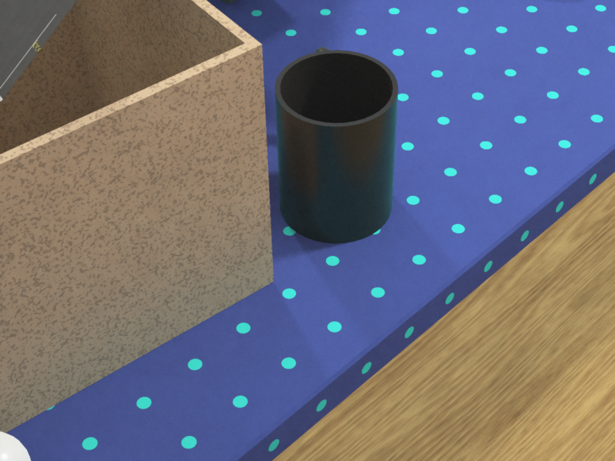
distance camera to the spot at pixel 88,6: 724 millimeters
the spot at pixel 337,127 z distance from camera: 655 millimeters
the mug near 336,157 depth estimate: 670 millimeters
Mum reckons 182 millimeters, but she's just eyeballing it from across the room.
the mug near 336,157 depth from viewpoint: 670 millimeters
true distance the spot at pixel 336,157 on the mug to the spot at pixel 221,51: 103 millimeters
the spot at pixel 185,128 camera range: 577 millimeters
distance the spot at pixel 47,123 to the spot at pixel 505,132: 303 millimeters
